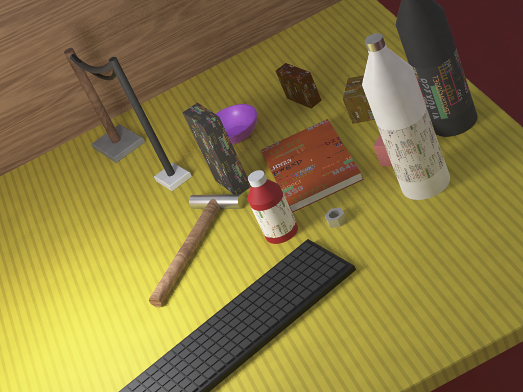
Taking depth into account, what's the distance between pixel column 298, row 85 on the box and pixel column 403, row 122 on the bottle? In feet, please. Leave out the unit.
1.5
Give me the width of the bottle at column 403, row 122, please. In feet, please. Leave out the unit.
0.3
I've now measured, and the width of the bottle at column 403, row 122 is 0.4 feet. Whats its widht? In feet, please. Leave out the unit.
0.4
